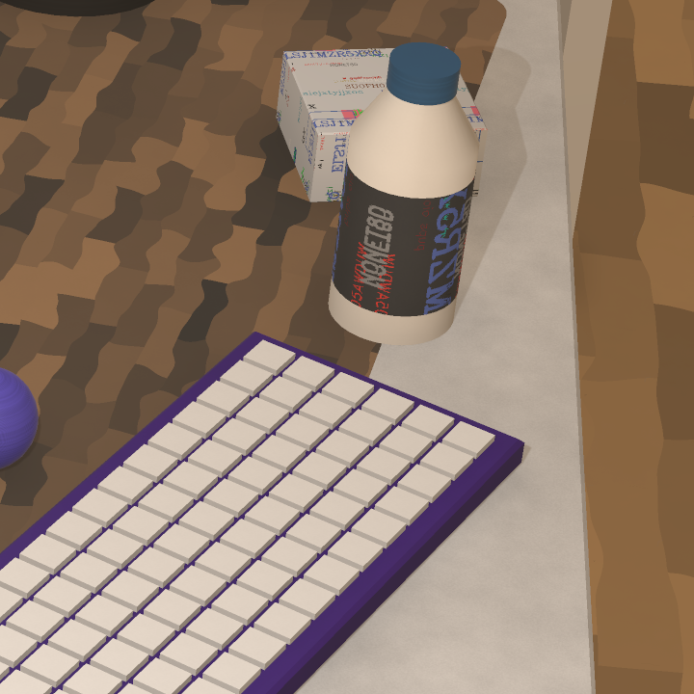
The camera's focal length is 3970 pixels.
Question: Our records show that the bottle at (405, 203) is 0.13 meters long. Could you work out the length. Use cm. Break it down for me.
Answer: Real span = 13.0 cm (your figure)
Answer: 13.0 cm
